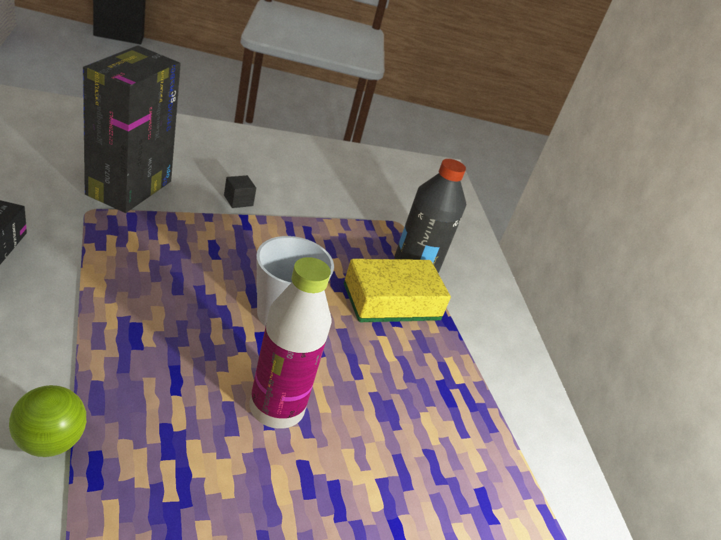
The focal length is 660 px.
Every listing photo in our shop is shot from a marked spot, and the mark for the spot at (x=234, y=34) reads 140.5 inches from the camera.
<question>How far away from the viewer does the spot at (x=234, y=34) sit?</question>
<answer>140.5 inches.</answer>
